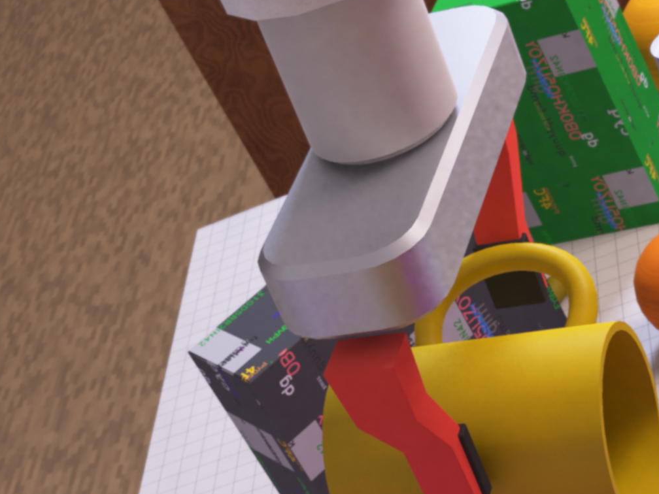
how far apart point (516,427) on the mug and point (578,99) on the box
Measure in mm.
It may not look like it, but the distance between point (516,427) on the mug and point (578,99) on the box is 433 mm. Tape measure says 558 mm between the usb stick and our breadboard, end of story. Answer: The straight-line distance between point (516,427) on the mug and point (578,99) on the box is 433 mm.
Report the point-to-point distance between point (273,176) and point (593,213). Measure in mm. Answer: The straight-line distance between point (273,176) and point (593,213) is 424 mm.
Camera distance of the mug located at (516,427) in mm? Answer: The depth of the mug located at (516,427) is 498 mm.
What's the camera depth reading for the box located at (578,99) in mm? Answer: The camera is separated from the box located at (578,99) by 910 mm.
